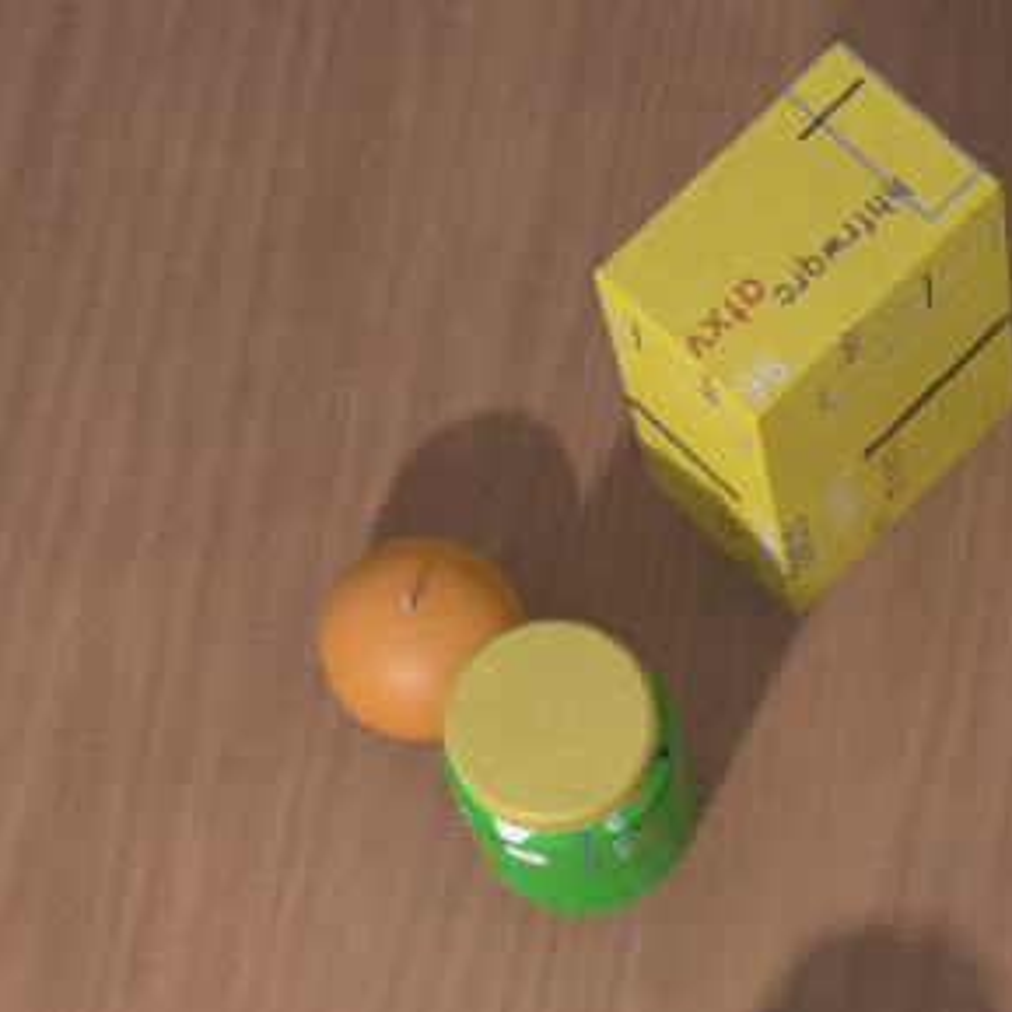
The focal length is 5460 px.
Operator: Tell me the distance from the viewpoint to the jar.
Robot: Roughly 5 ft from the viewpoint.
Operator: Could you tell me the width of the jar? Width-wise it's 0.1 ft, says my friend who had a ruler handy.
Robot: 0.1 ft wide.
